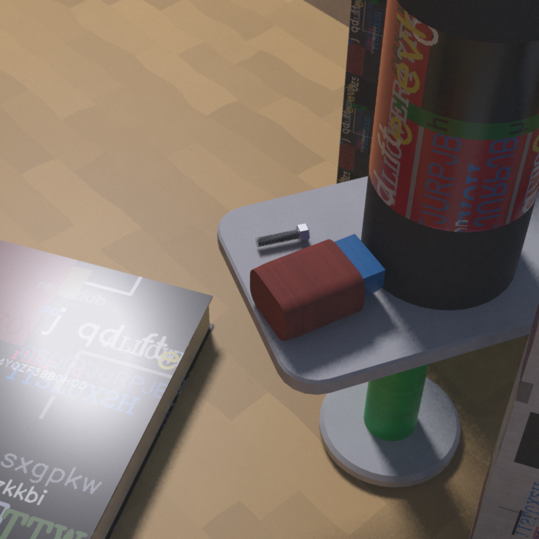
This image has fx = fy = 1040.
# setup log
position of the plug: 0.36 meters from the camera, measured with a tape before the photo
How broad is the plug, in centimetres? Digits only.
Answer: 2.8
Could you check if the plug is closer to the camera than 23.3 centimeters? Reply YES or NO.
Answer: NO
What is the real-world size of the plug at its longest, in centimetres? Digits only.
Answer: 4.6
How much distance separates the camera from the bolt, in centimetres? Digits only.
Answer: 39.7
